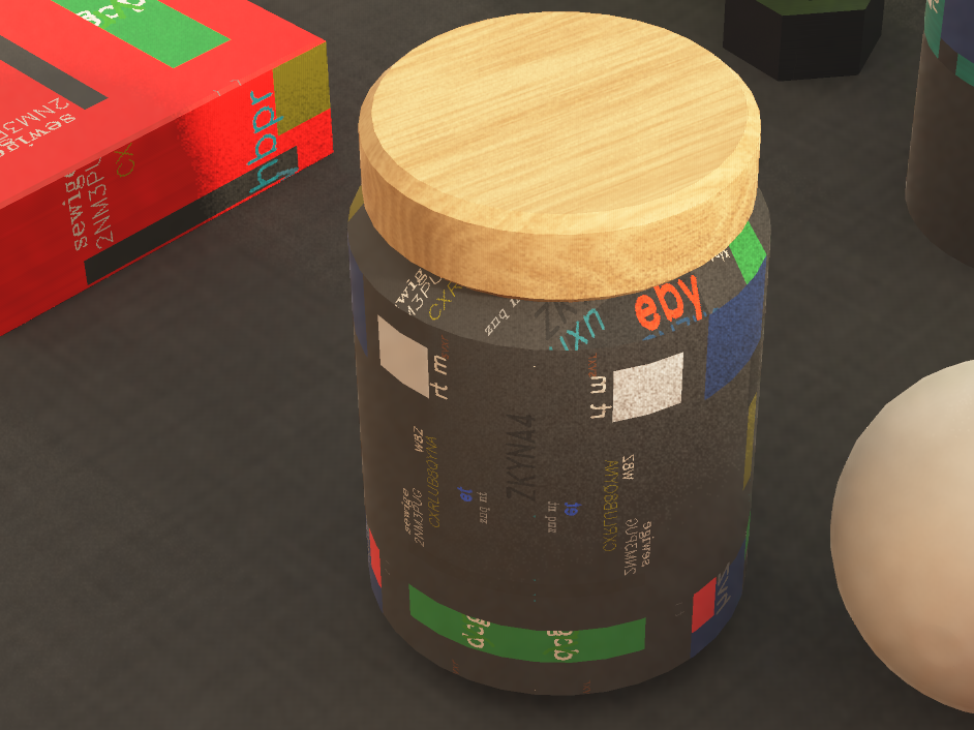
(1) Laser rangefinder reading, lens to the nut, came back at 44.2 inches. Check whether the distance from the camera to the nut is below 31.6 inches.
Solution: No.
